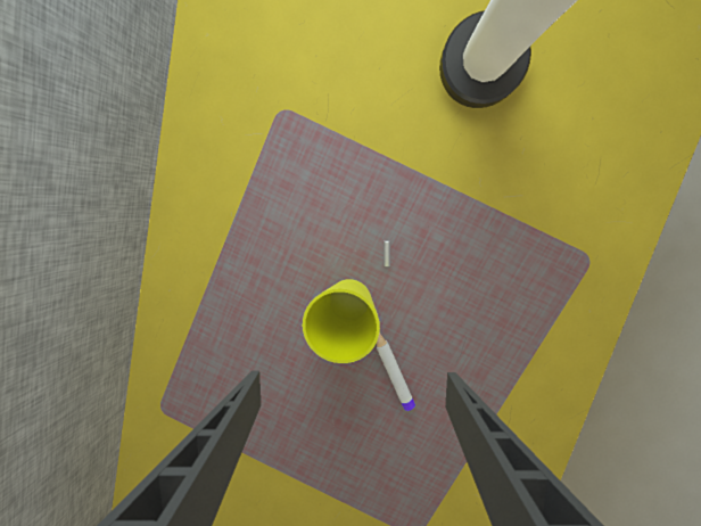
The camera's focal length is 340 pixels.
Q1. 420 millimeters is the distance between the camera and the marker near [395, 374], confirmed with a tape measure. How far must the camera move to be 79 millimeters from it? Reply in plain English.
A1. That comes to 341 millimeters.

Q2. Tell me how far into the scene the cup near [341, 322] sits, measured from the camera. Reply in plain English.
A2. 415 millimeters.

